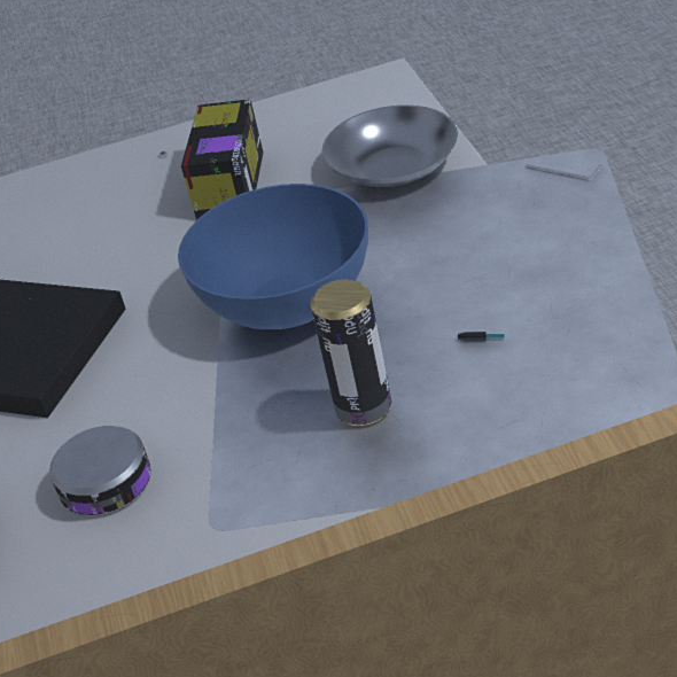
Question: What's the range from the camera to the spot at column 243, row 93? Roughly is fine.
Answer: about 11 feet

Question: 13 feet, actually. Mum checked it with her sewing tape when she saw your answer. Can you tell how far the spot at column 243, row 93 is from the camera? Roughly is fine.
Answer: 13 feet

